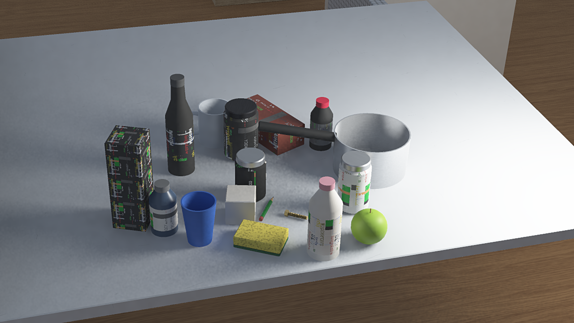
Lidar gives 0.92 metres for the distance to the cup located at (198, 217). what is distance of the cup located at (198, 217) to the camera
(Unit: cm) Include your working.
Distance = 92.0 cm (your figure)
No estimate is needed, so the answer is 92.0 cm.
